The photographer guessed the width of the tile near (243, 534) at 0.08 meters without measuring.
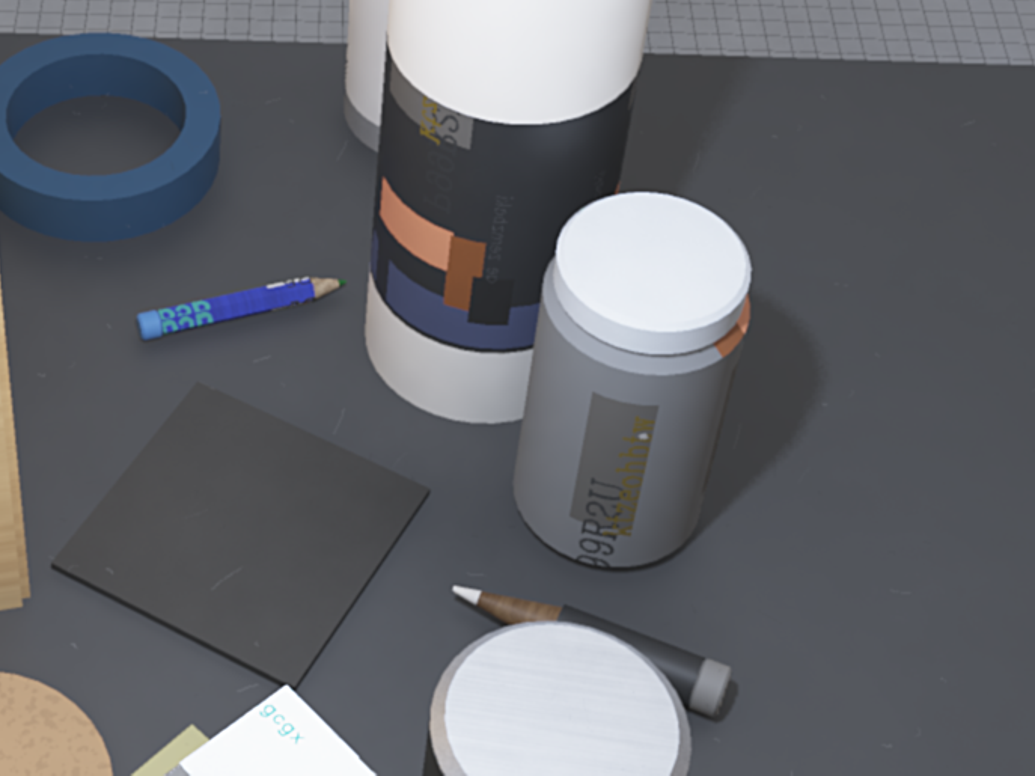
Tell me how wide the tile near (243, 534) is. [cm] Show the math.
Distance ≈ 81.9 cm
Edges: (127, 470), (361, 591)
Apparent span = sqrt((361 - 127)^2 + (591 - 470)^2) = 263 px
Focal length ≈ 2250 px
True span = distance * apparent span / focal length = 81.9 * 263 / 2250 = 9.6 cm
